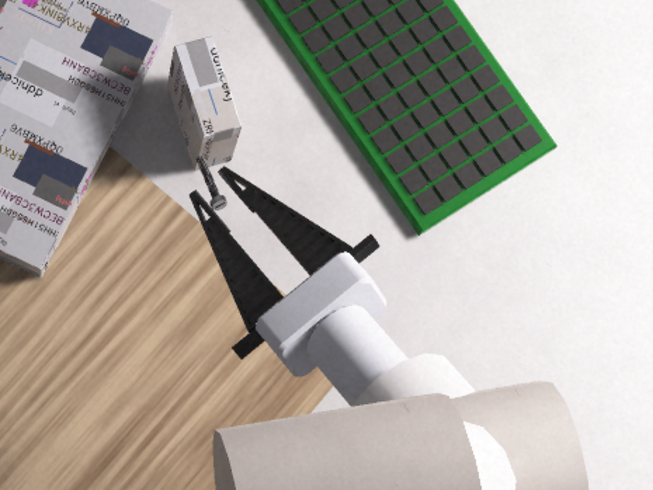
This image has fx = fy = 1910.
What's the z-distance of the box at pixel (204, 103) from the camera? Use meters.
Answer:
The box at pixel (204, 103) sits 1.375 m from the camera.
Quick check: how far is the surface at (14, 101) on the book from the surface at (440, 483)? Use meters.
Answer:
Going straight from the surface at (14, 101) on the book to the surface at (440, 483) covers 0.632 m.
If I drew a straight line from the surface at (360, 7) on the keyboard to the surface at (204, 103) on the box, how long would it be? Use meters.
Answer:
From the surface at (360, 7) on the keyboard to the surface at (204, 103) on the box it is 0.18 m.
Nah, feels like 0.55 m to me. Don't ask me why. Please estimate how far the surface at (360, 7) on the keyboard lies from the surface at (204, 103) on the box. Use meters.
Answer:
Going straight from the surface at (360, 7) on the keyboard to the surface at (204, 103) on the box covers 0.18 m.
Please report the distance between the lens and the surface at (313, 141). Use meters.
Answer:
The depth at the surface at (313, 141) is 1.475 m.
